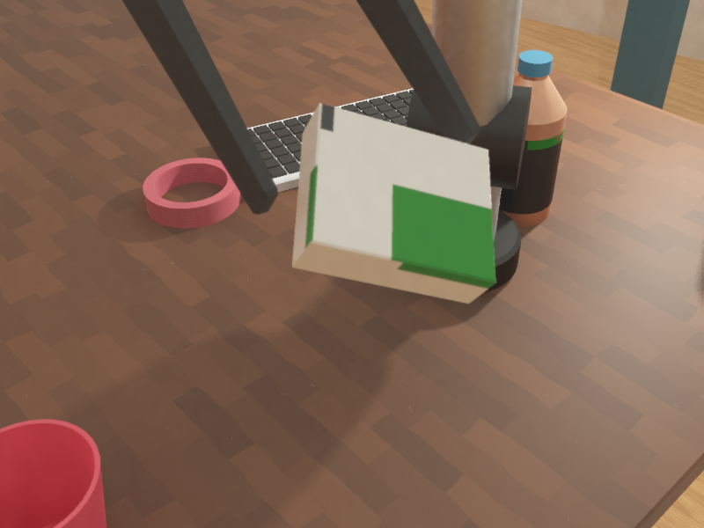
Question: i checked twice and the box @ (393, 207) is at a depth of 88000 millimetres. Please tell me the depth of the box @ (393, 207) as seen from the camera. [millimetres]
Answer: It looks closer to 288 millimetres, so I'd double-check that 88000 millimetres.

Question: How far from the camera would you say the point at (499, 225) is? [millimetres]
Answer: 706 millimetres

